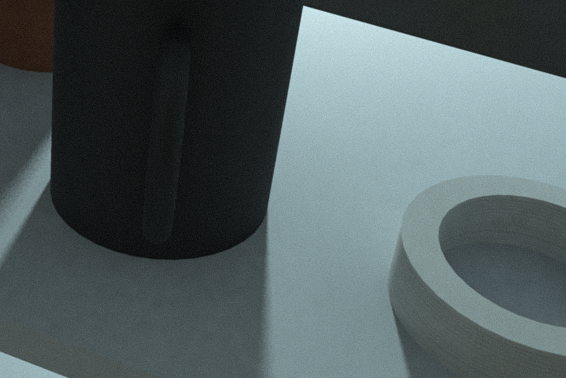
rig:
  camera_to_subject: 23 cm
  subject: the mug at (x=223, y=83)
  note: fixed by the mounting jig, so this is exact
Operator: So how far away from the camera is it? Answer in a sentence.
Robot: The stated value is 23 cm.
